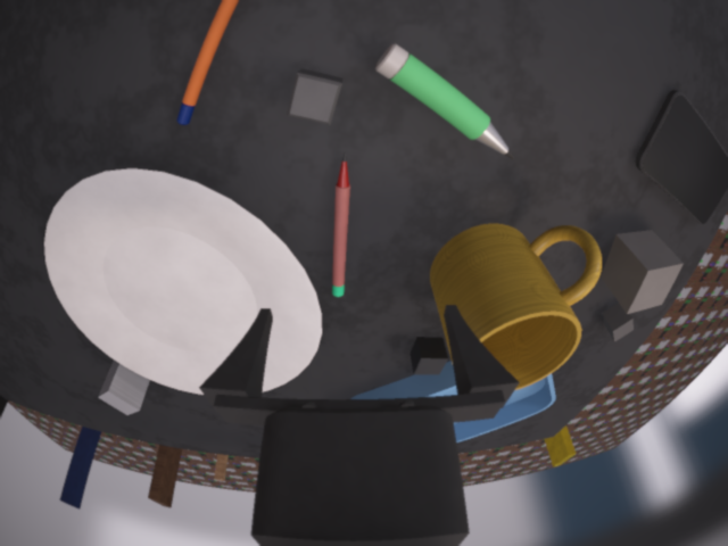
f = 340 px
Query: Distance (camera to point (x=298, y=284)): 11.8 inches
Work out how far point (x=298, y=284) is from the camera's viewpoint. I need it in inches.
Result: 11.8 inches from the camera.
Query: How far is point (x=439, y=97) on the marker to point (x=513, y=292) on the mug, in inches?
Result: Straight line: 5.8 inches.
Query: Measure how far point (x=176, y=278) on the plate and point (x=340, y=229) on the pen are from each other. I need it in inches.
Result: I get 7.1 inches.
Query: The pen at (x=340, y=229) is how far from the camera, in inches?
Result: 11.1 inches from the camera.
